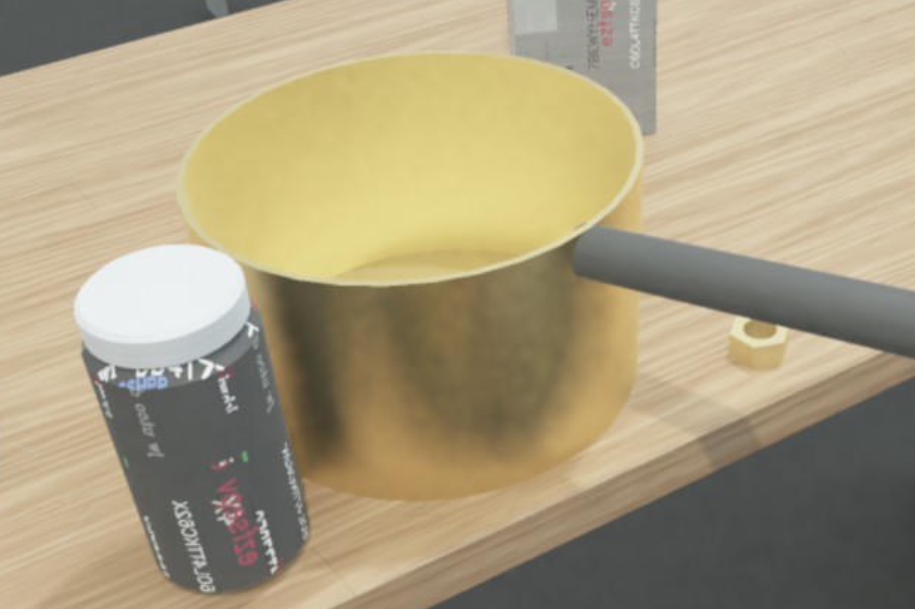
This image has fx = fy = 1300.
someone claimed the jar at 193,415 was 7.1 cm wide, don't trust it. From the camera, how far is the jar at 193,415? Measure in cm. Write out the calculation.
Real size: about 6.2 cm
Edges: (115, 446), (277, 388)
Size in pixels = sqrt((277 - 115)^2 + (446 - 388)^2) = 172 px
Depth = focal length * real size / size in pixels = 1300 * 6.2 / 172 = 46.9 cm
